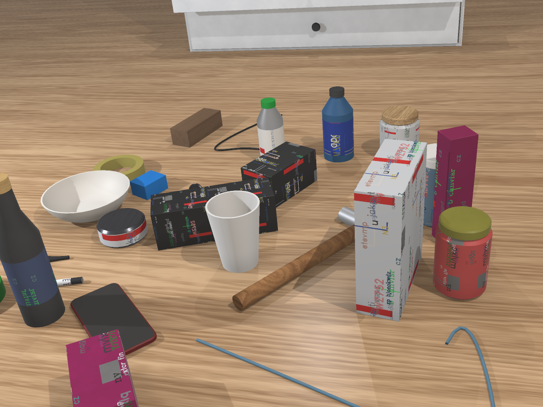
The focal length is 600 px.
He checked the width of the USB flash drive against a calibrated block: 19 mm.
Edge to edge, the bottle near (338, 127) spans 61 mm.
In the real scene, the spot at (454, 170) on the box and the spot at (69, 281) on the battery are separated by 621 mm, point to point.
